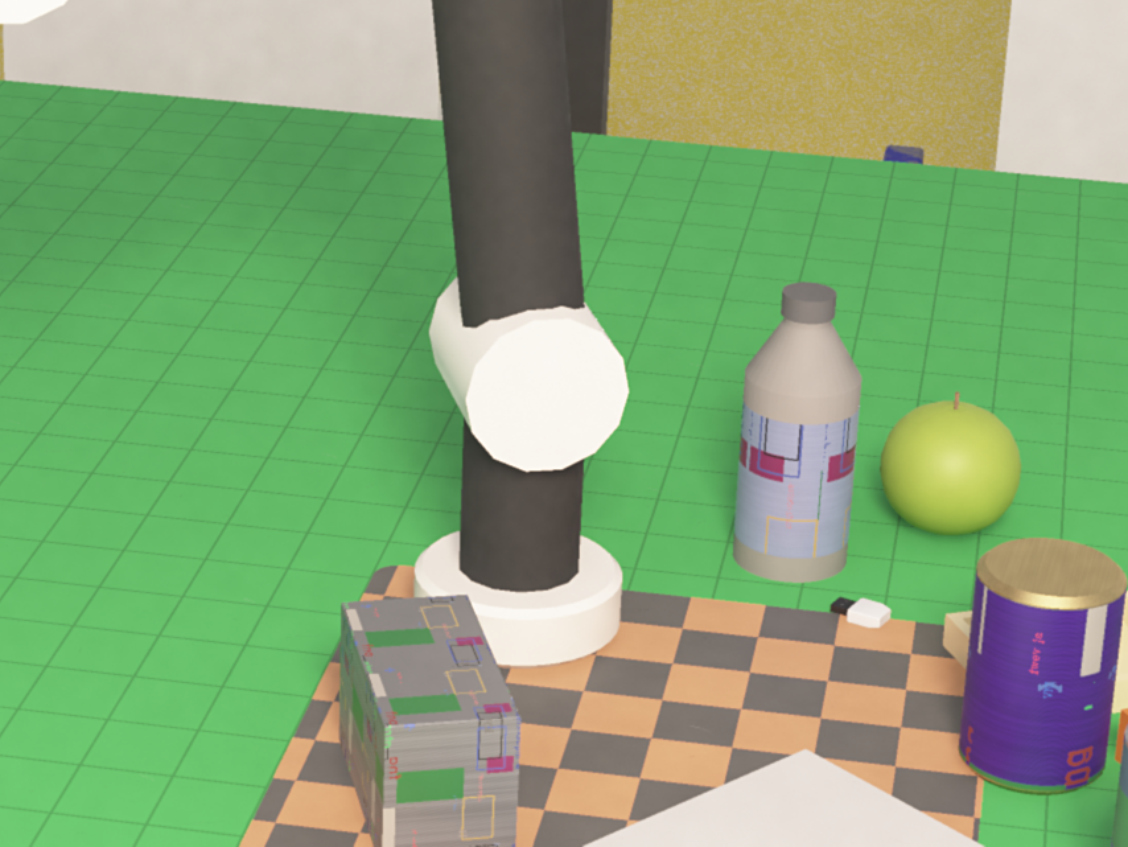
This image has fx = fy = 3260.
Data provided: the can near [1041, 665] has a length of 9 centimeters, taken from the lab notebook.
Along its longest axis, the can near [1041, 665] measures 9 centimeters.
